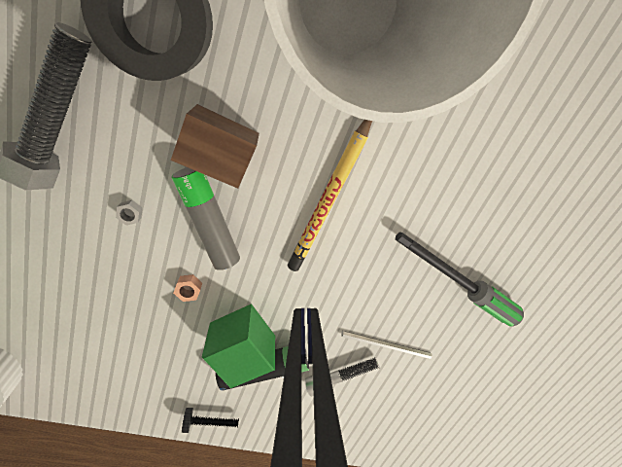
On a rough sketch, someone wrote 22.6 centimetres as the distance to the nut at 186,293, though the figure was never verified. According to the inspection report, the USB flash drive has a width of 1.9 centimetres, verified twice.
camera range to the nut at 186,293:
26 centimetres
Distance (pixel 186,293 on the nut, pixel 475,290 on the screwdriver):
20.7 centimetres
